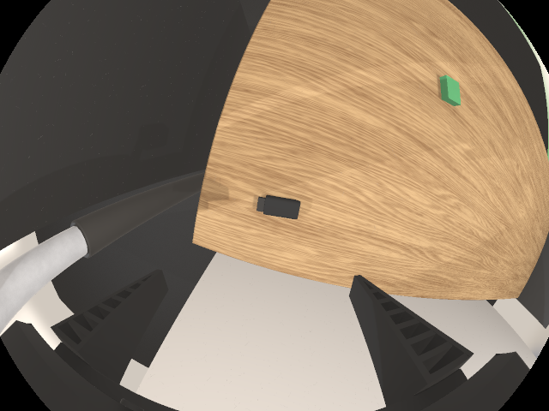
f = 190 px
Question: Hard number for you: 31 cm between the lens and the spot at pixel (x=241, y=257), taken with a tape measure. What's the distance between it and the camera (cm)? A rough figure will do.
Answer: 31 cm

